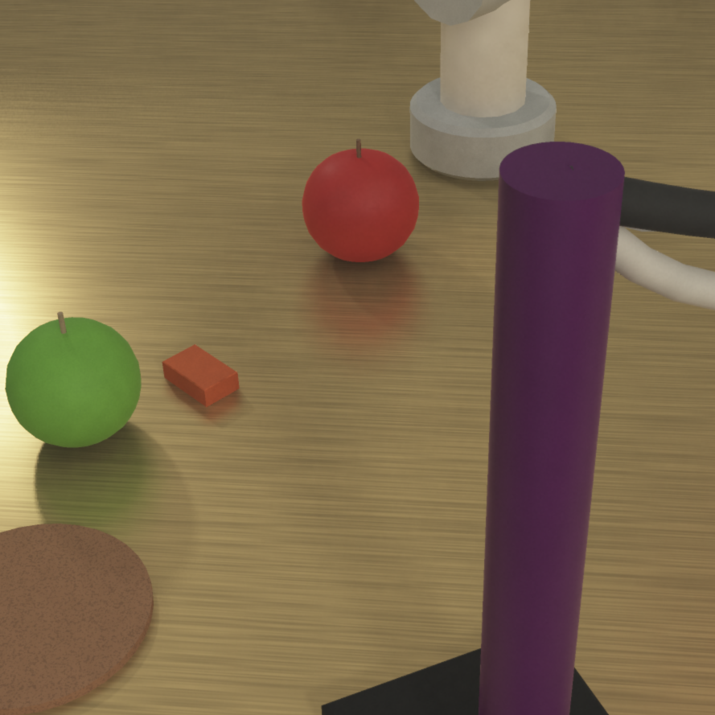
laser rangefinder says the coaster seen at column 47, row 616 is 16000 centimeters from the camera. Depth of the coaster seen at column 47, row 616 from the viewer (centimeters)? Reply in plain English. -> It looks closer to 51.2 centimeters, so I'd double-check that 16000 centimeters.
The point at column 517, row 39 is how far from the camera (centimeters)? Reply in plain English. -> Approximately 76.2 centimeters.
